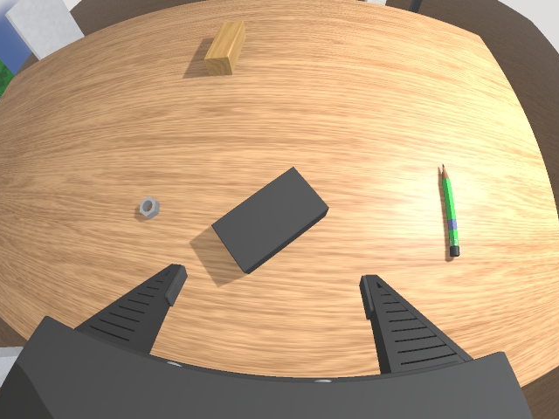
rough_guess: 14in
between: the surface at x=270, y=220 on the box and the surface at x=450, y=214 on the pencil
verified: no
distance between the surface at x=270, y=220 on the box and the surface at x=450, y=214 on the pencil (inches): 7.2
